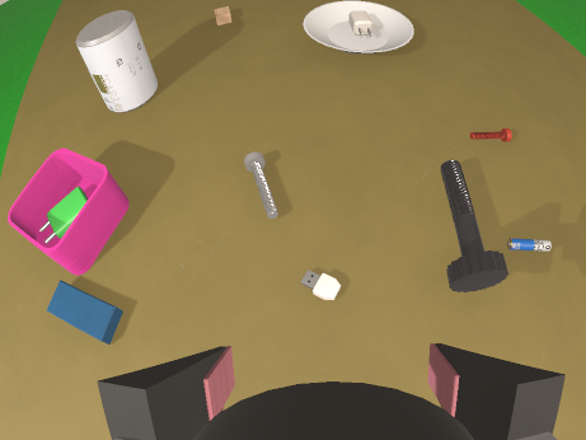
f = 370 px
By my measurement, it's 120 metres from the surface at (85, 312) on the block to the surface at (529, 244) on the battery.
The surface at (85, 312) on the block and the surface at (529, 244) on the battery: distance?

Roughly 0.391 metres. The 120 metres figure must have the wrong number or unit.

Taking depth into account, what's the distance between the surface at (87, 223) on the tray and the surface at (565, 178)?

0.485 metres

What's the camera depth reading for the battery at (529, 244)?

0.278 metres

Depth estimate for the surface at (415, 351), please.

0.254 metres

